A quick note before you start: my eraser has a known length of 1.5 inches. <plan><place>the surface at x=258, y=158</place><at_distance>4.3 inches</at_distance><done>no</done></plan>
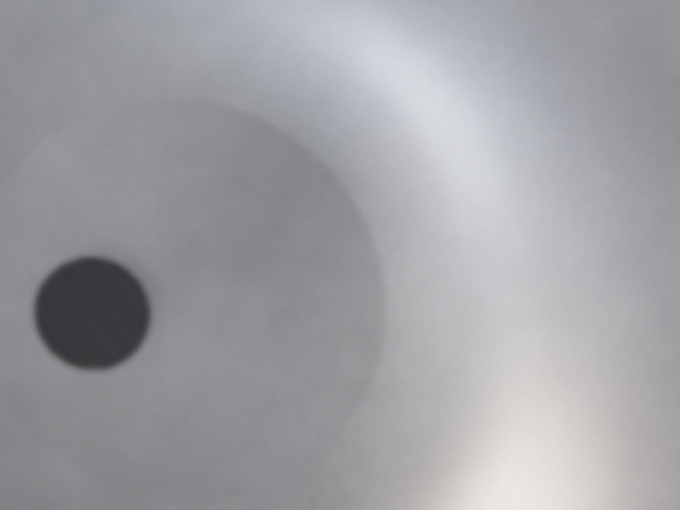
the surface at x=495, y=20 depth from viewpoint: 5.3 inches.
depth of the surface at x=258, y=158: 6.3 inches.
